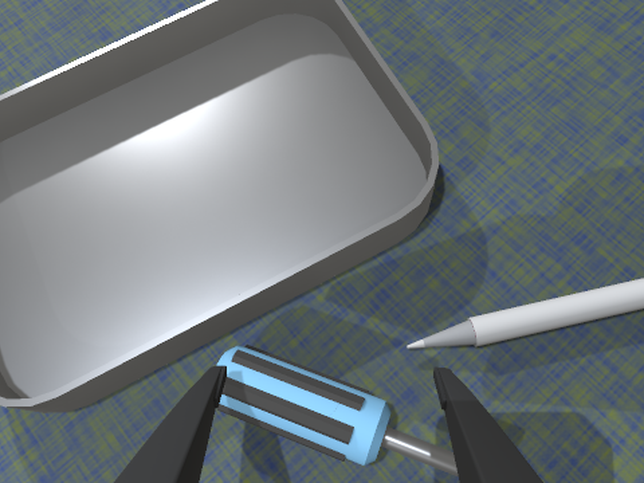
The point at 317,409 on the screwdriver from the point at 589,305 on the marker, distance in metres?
0.108
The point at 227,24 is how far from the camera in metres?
0.279
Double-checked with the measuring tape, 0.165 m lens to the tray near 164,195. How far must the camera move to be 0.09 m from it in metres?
0.075
